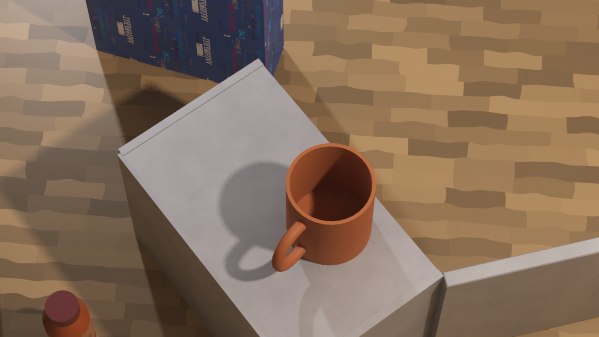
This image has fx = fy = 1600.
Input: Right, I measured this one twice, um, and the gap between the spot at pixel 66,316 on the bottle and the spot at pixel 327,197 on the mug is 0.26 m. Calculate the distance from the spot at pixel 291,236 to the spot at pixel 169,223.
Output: 0.14 m
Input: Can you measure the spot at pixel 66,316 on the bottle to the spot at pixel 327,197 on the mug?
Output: 0.26 m
